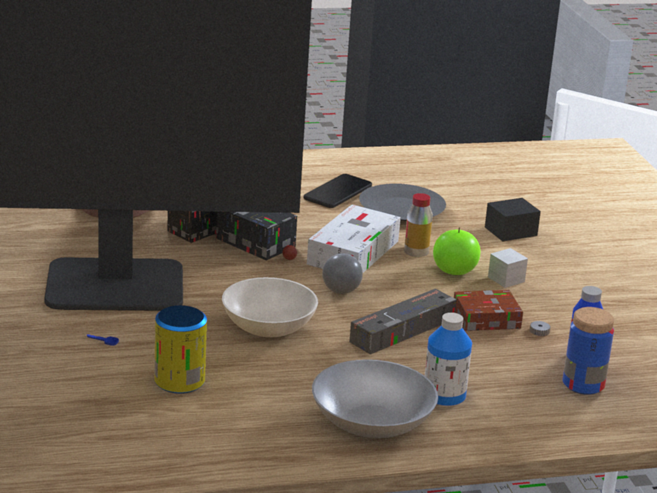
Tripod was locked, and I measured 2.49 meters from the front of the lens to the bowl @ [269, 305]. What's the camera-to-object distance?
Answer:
2.49 meters
